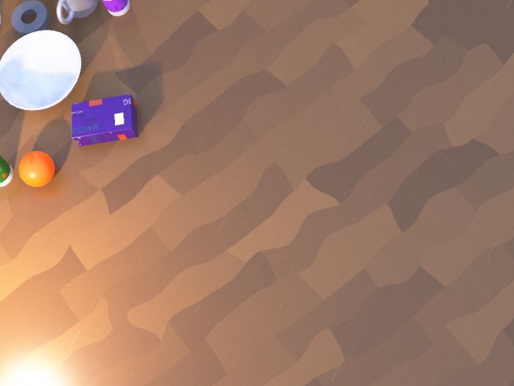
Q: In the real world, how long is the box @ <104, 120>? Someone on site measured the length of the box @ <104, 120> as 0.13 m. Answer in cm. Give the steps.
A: Actual size ≈ 13.0 cm (from the question)
So the length is 13.0 cm.
